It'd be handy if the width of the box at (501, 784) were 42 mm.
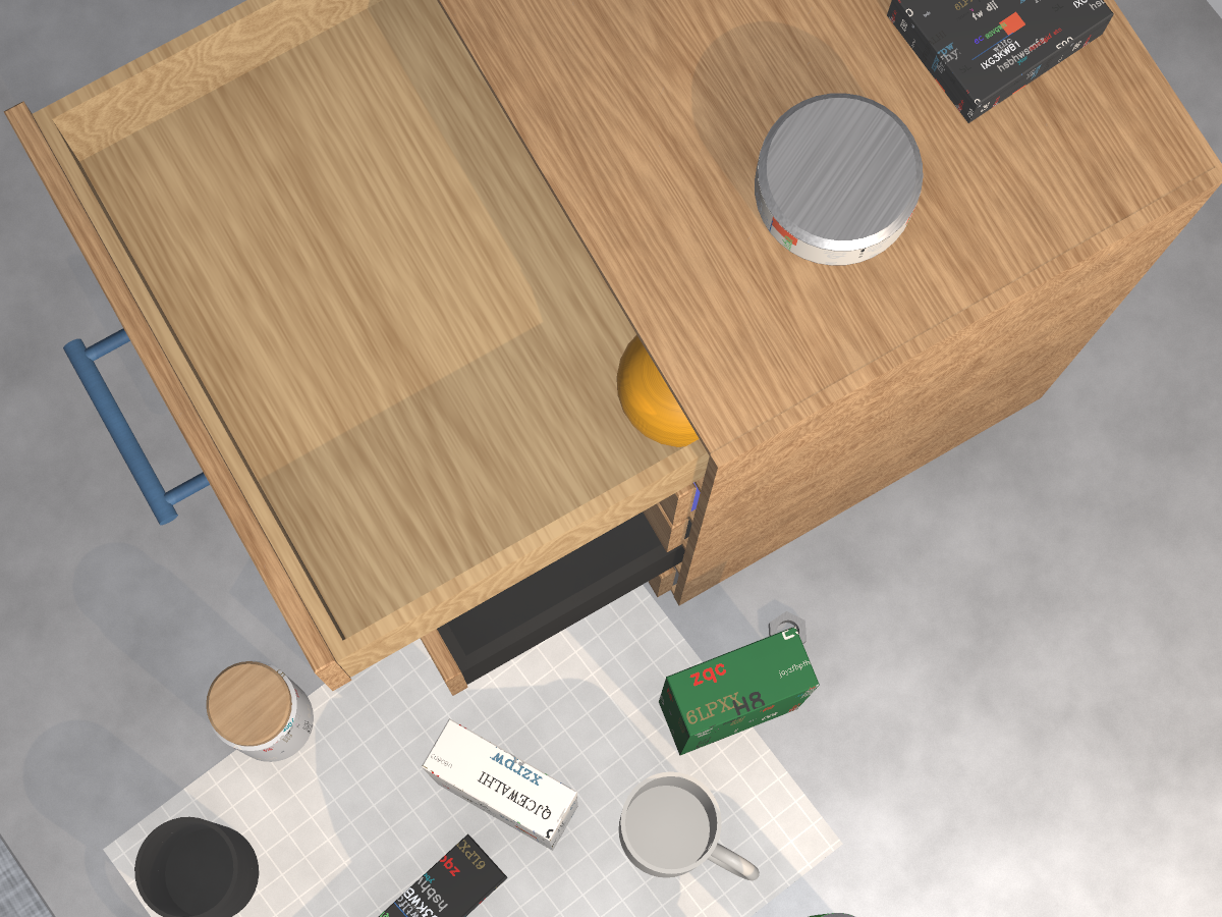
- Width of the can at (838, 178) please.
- Approx. 84 mm
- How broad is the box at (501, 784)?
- Approx. 40 mm
